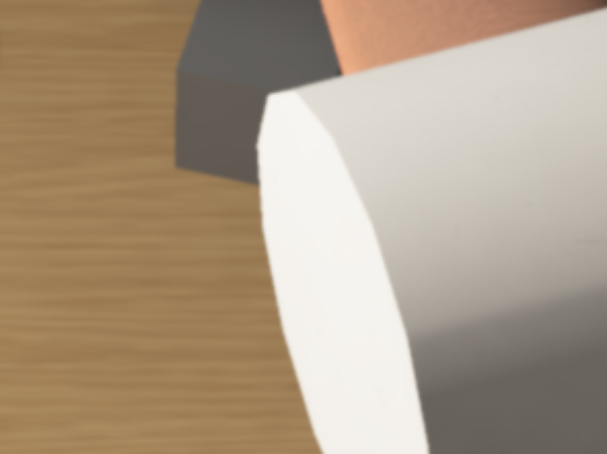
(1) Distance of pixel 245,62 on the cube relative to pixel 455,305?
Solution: It's about 73.5cm.
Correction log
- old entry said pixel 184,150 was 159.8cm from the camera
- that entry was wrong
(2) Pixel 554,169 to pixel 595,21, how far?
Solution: Straight line: 4.3cm.
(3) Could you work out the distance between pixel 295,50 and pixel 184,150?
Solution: Somewhere around 5.3cm.
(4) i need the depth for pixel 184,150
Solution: 172.1cm or so.
